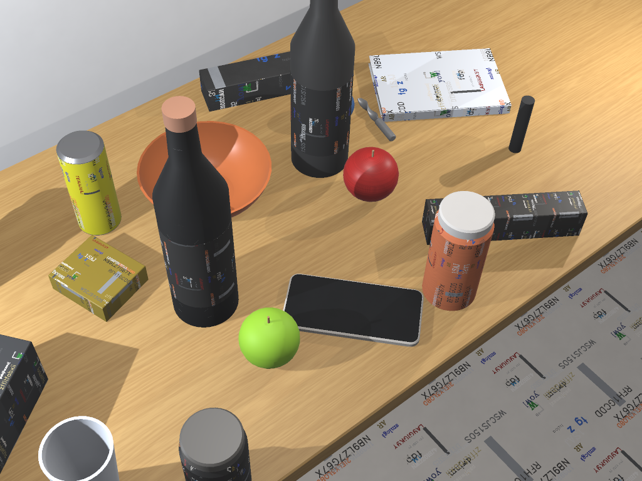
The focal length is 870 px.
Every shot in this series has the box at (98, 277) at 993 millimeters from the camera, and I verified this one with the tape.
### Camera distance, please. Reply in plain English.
993 millimeters, going by the figure you gave.

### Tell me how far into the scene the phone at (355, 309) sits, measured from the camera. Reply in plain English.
997 millimeters.

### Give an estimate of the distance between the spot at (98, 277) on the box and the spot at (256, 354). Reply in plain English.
I get 216 millimeters.

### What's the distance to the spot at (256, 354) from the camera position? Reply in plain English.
That's 916 millimeters.

